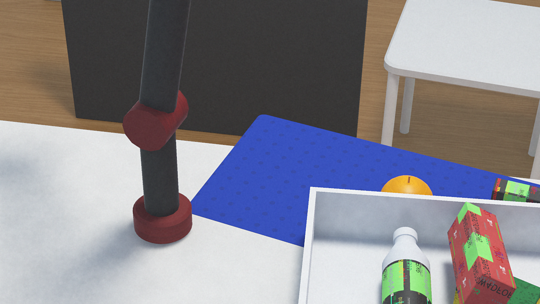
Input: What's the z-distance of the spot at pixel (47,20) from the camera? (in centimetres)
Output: 340.2
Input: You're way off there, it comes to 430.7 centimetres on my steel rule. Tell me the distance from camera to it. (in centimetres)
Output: 430.7
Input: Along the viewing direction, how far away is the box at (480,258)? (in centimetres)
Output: 129.9
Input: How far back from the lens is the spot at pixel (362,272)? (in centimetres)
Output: 148.8
